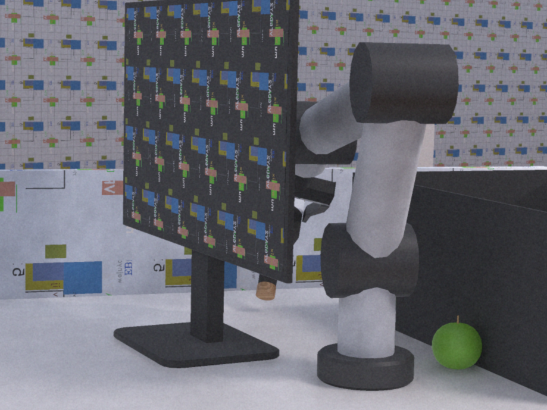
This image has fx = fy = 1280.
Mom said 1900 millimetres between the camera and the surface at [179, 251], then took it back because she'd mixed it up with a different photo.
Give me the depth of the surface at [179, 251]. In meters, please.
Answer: ~2.15m
